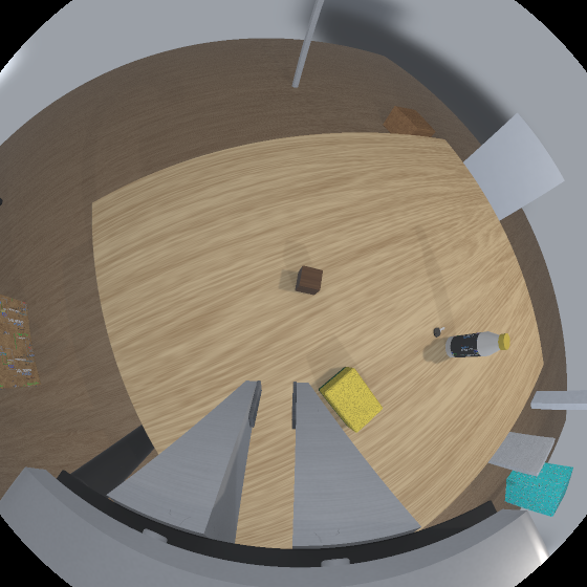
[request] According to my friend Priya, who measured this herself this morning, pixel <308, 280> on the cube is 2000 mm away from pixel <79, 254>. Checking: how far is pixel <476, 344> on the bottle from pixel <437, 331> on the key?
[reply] 128 mm
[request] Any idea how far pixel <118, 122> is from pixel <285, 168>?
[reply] 2909 mm
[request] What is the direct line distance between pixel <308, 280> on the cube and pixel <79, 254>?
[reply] 2000 mm
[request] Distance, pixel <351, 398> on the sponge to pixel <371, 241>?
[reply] 399 mm
